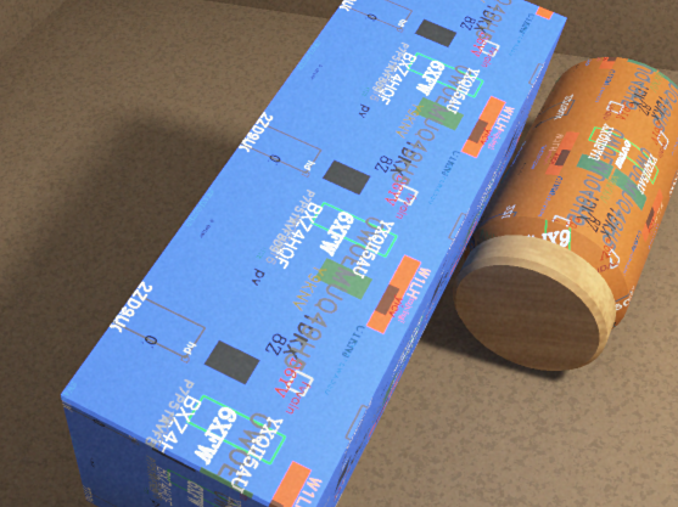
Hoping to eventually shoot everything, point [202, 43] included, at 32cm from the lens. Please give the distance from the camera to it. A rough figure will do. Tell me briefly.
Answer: Point [202, 43] is at a depth of 58cm.
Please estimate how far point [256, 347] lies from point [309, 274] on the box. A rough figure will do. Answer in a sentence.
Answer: The straight-line distance between point [309, 274] on the box and point [256, 347] is 3cm.
